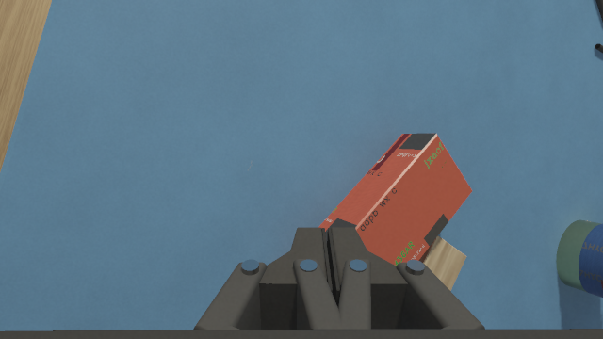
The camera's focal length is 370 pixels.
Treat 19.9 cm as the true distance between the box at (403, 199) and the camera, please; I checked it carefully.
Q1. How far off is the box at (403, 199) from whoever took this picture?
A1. 19.9 cm

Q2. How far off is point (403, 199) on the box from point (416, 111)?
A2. approx. 6.8 cm

